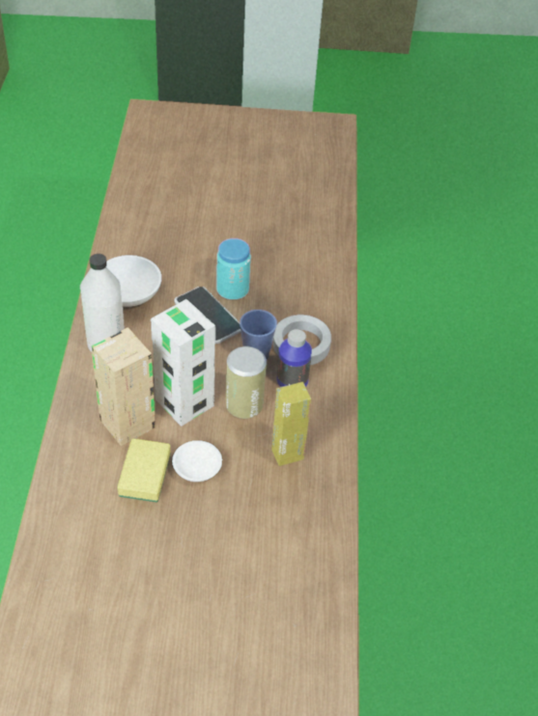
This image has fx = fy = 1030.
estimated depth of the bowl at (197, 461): 1.7 m.
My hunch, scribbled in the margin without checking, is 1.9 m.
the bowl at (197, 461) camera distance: 1.7 m.
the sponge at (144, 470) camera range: 1.7 m.
